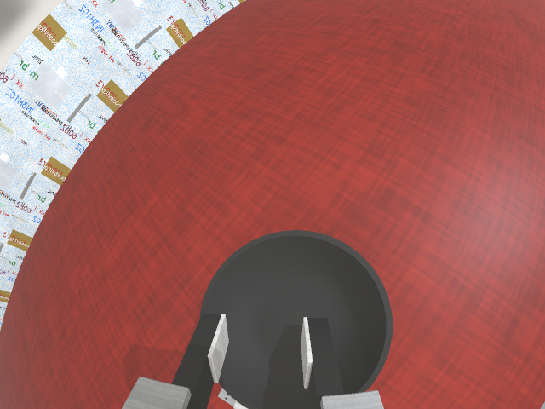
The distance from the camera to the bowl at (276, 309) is 0.137 m.
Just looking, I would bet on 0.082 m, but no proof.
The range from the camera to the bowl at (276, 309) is 0.137 m.
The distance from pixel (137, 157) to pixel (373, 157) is 0.241 m.
